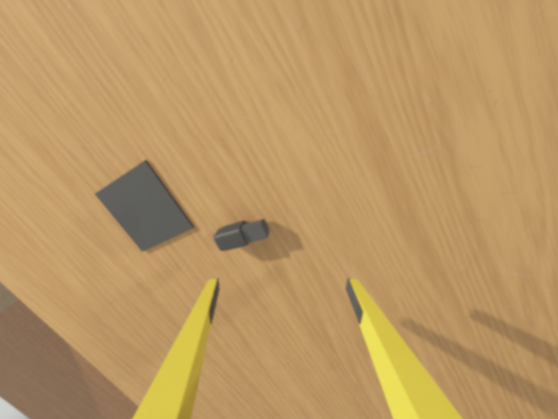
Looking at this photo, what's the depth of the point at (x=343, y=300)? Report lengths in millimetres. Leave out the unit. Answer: 215
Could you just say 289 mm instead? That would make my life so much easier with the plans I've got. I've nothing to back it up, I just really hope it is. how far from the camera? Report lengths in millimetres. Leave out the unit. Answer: 215
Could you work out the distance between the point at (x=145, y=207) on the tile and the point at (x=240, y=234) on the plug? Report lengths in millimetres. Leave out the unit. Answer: 88
